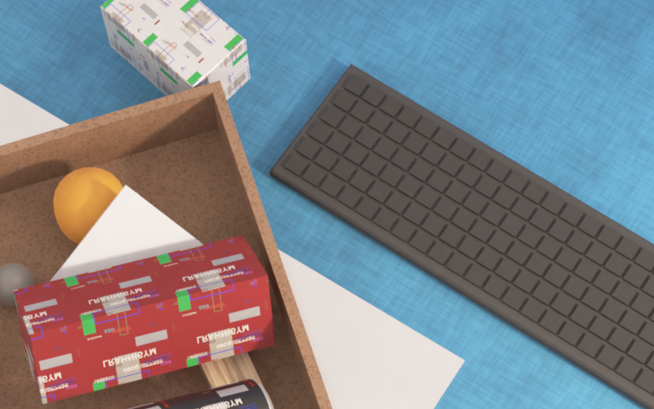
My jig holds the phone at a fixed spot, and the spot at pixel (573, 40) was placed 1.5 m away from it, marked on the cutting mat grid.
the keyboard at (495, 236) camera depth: 1.4 m.
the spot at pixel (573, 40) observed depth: 1.5 m.
